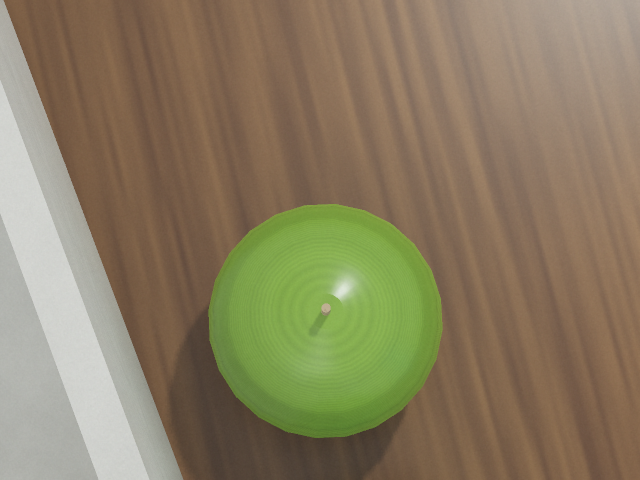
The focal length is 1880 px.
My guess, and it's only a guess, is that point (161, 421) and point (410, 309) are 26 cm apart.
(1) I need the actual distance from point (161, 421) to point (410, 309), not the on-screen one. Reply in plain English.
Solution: About 9.8 cm apart.
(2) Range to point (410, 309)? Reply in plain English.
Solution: 53.3 cm, roughly.
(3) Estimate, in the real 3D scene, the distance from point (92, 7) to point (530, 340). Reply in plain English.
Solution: About 17.5 cm, straight-line.
